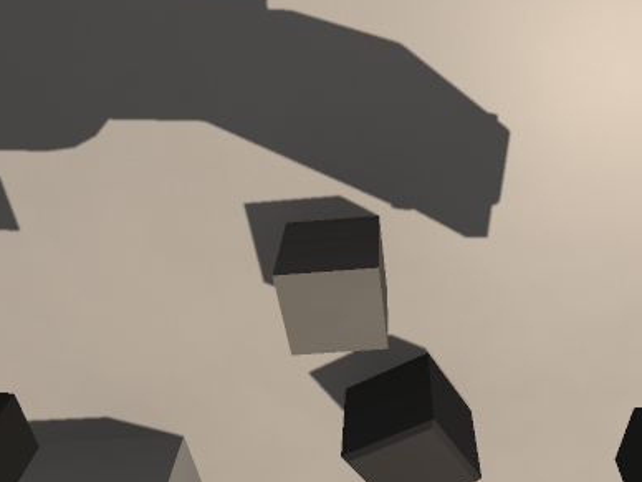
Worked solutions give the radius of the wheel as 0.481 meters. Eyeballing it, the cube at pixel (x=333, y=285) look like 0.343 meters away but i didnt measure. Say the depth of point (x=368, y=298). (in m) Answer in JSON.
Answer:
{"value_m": 0.123}
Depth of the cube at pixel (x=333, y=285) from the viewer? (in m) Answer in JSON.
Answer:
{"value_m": 0.122}
